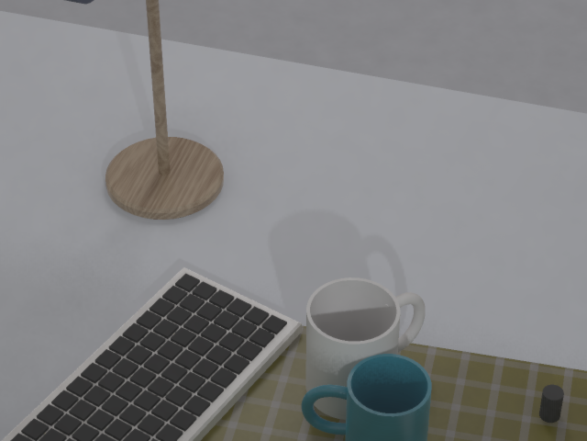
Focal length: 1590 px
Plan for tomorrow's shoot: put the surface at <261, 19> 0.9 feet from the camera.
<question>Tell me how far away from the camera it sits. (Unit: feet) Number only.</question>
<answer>11.1</answer>
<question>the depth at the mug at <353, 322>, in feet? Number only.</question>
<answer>4.5</answer>
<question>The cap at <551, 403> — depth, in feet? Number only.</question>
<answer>4.3</answer>
